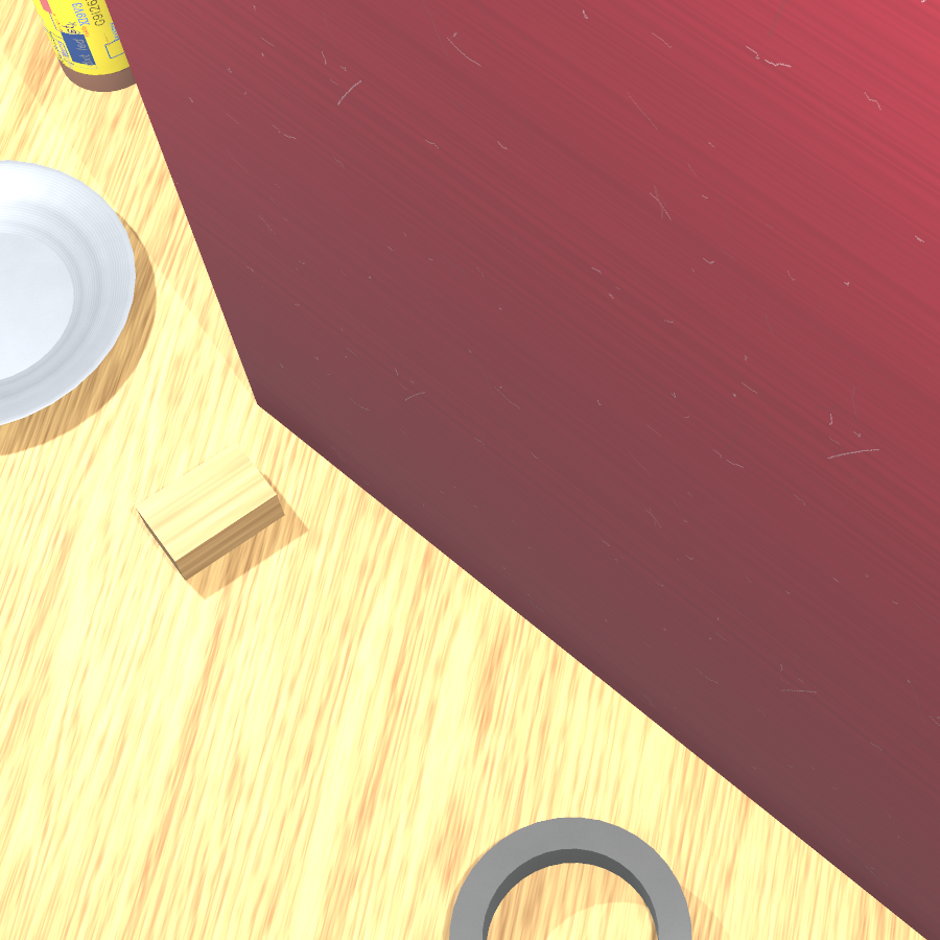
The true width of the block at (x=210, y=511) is 0.058 m.
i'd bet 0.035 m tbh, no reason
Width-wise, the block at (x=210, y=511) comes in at 0.058 m.
